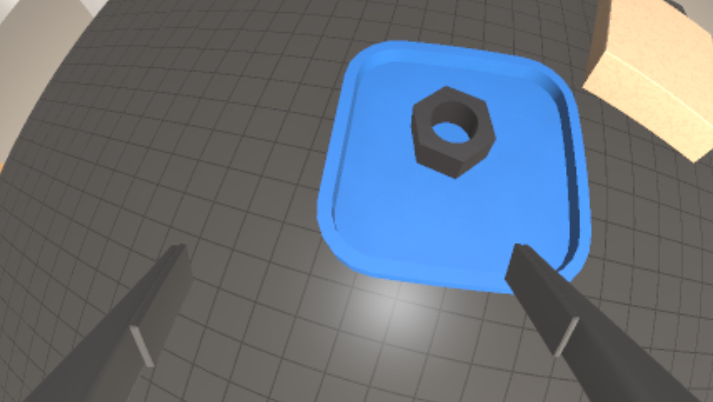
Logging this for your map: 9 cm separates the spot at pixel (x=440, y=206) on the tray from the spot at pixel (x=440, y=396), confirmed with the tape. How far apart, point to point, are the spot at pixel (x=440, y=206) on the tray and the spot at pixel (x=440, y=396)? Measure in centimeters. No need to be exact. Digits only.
9
